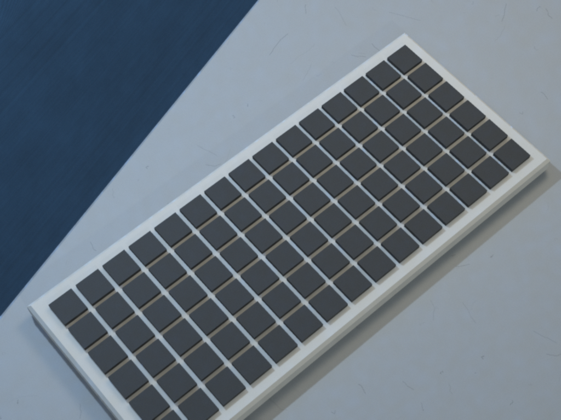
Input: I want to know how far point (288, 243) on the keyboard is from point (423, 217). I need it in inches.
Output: Just about 3.2 inches.
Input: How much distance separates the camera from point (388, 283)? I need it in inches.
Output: Approximately 24.5 inches.
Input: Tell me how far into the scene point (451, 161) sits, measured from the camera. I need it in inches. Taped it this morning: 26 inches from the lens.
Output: The depth is 26 inches.
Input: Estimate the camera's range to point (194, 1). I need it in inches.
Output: That's 51.1 inches.
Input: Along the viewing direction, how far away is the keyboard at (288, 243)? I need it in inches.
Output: 24.9 inches.
